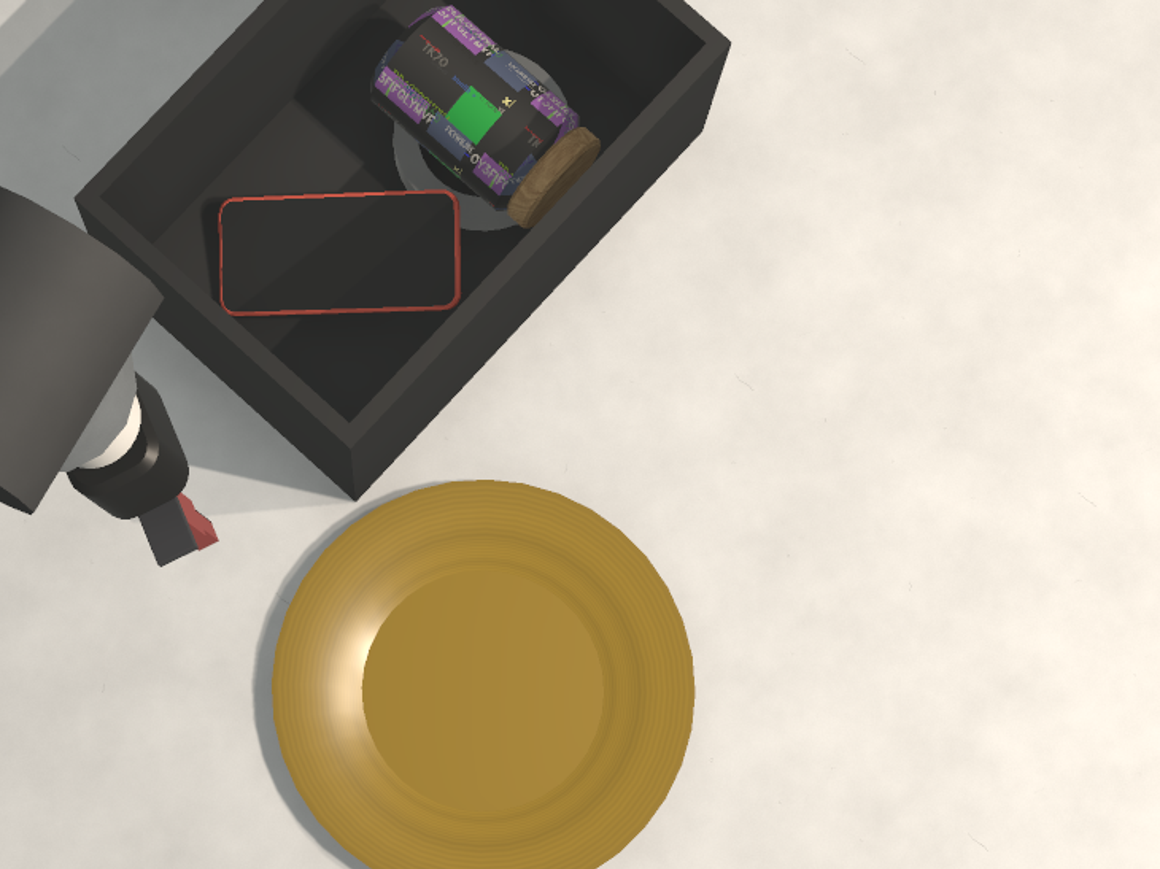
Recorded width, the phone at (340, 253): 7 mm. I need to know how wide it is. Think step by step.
7 mm can't be right, so I'll go by the picture.
Distance from the camera ≈ 181.1 cm
Opposite edges: (337, 194), (341, 311)
Apparent size = √((341 − 337)² + (311 − 194)²) = 117 px
Focal length ≈ 3160 px
Physical size = distance from the camera × apparent size / focal length = 181.1 × 117 / 3160 = 6.7 cm
